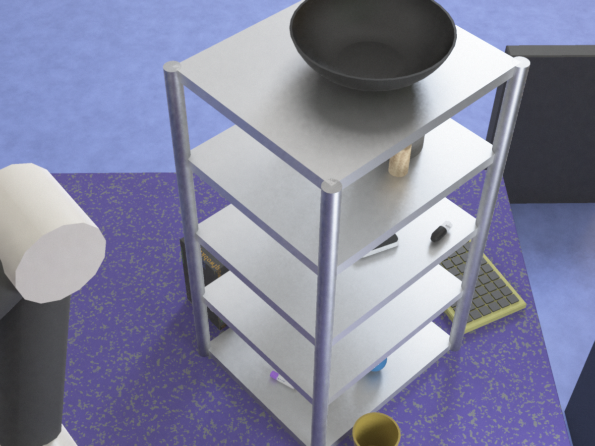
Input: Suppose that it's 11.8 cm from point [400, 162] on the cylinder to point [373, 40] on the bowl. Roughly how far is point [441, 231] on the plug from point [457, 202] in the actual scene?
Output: 37.9 cm
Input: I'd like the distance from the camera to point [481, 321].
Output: 117 cm
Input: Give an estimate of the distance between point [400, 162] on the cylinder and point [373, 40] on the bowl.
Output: 11.8 cm
